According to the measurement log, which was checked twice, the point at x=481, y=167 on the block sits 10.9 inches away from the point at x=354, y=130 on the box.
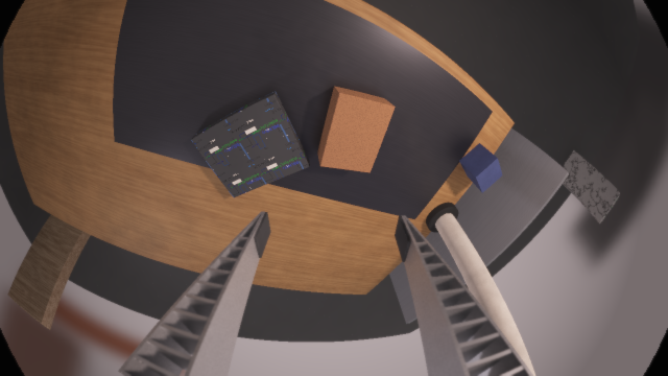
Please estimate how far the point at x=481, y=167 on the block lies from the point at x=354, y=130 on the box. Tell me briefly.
I'll go with the given 10.9 inches.
